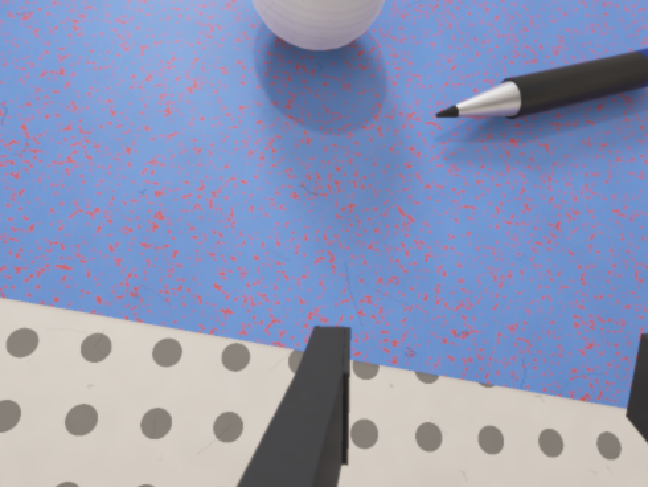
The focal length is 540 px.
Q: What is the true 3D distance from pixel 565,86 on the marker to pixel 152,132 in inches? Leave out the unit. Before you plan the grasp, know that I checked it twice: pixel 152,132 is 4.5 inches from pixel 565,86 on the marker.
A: 4.5
